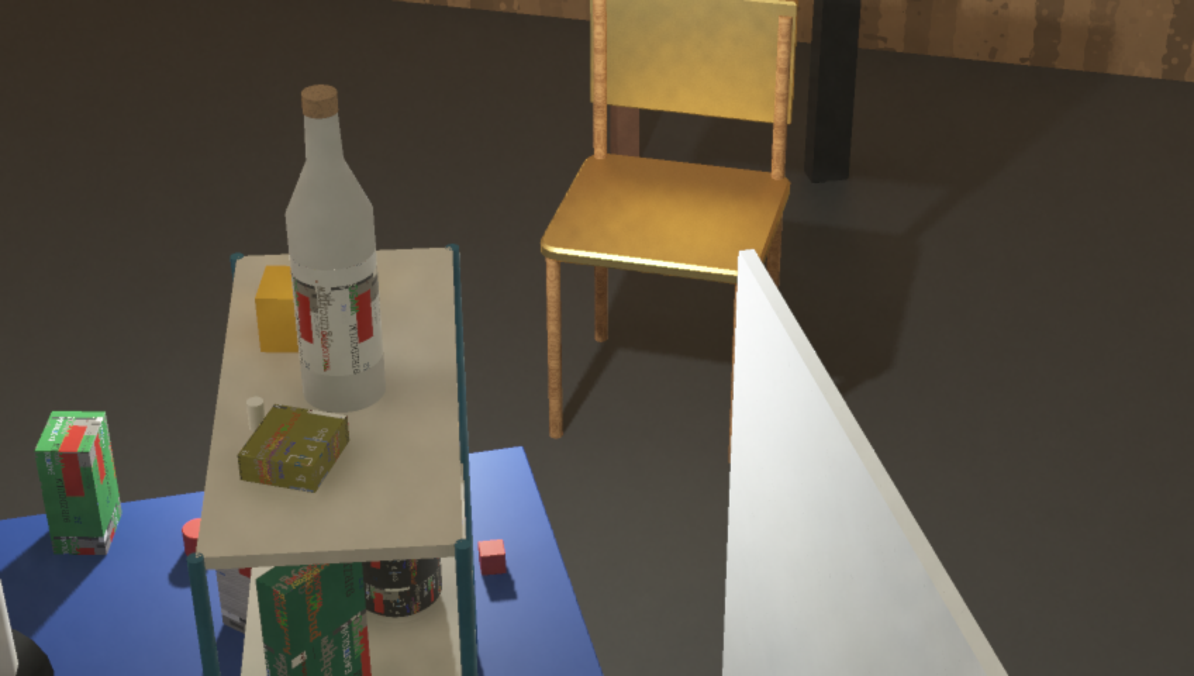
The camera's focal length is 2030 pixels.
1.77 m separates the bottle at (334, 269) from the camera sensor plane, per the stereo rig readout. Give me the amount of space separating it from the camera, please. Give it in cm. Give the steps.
Distance from the camera = 177.0 cm (from the question)
There's nothing to calculate: the depth is 177.0 cm.
